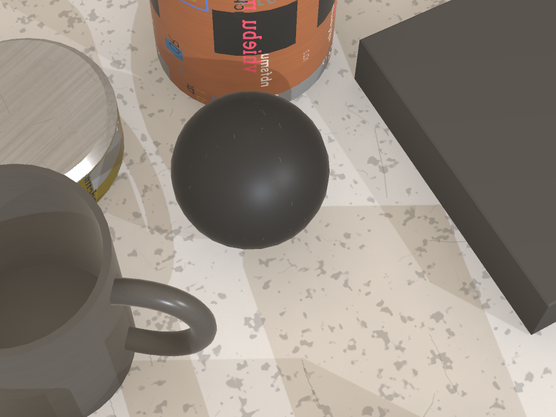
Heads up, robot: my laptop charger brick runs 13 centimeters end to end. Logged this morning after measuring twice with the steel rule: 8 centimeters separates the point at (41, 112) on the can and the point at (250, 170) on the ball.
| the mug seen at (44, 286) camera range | 35 centimeters |
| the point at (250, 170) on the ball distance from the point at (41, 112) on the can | 8 centimeters |
